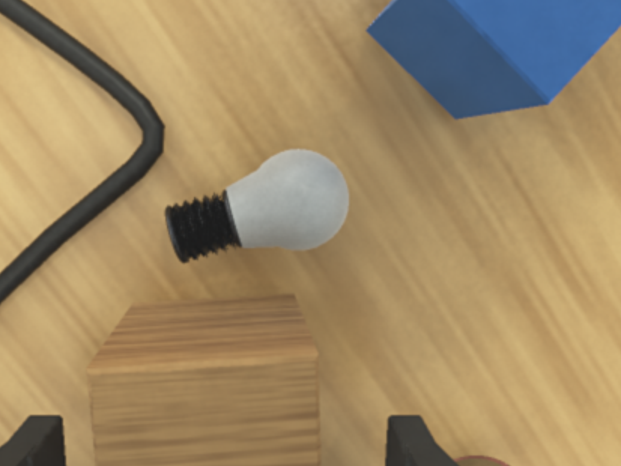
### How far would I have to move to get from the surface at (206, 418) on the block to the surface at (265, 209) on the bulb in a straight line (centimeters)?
5 centimeters

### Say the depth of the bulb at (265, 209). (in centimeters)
12 centimeters

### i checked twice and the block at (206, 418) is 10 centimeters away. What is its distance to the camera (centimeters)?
10 centimeters

